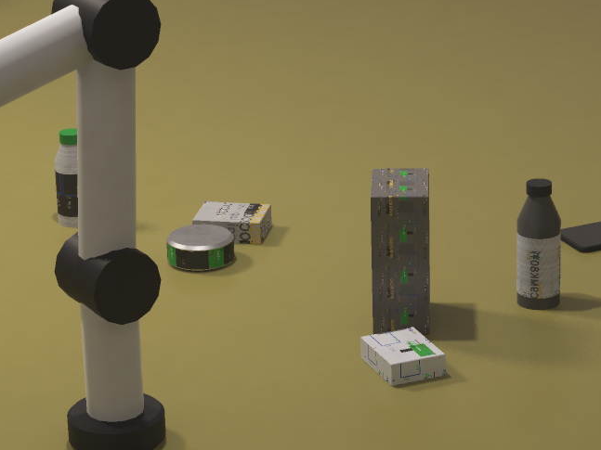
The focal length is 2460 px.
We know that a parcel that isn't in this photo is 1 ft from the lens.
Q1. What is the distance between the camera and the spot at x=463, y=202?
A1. Depth: 10.8 ft.

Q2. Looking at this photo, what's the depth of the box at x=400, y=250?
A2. Maybe 9.3 ft.

